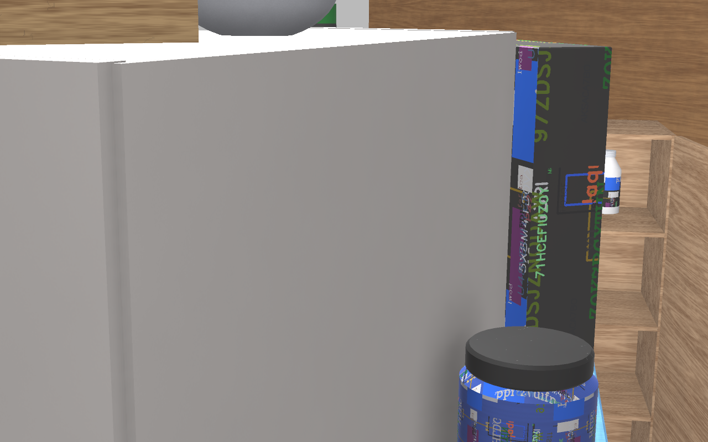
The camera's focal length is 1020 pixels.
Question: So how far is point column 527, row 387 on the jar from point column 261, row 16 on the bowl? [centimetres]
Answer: 24.4cm.

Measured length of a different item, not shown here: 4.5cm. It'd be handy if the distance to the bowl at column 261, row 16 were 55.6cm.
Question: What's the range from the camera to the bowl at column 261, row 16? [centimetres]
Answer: 52.5cm.

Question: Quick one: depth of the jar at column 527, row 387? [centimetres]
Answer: 55.6cm.

